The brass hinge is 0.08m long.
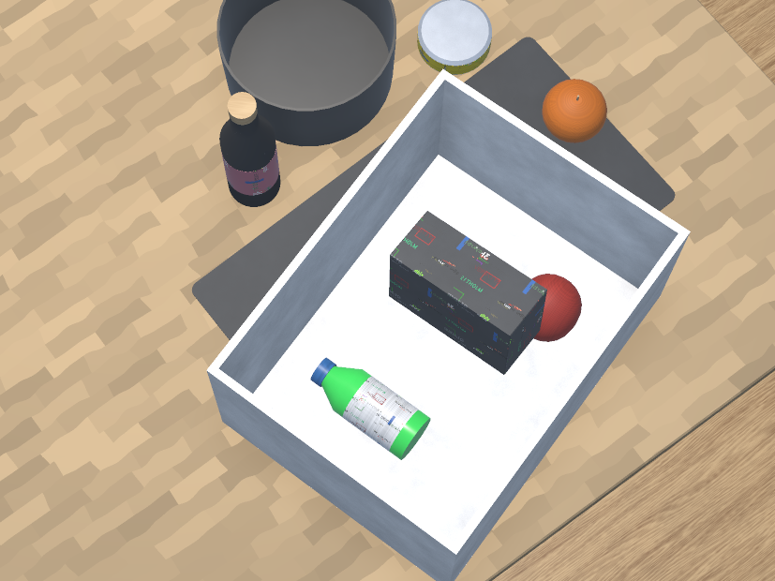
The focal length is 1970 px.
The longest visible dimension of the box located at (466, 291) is 0.17m.
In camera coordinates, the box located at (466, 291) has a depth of 1.99m.
